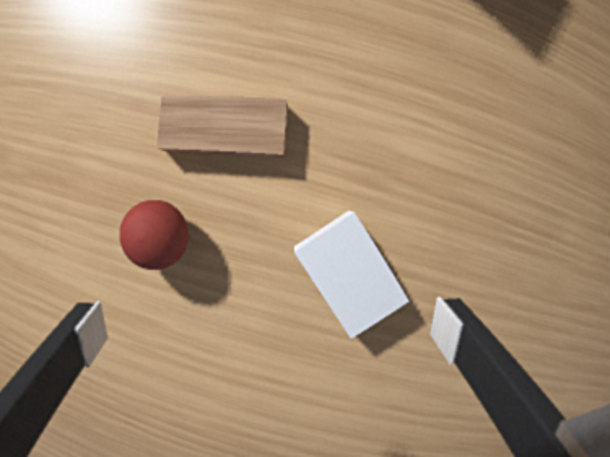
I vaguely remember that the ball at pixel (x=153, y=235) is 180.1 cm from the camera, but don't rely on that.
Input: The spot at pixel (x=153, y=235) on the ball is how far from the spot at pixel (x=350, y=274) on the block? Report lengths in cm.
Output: ~11.2 cm.
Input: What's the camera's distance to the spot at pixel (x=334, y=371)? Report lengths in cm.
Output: ~25.1 cm.
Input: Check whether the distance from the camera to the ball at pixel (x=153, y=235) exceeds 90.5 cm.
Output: No.
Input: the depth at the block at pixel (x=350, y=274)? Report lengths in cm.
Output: ~22.1 cm.
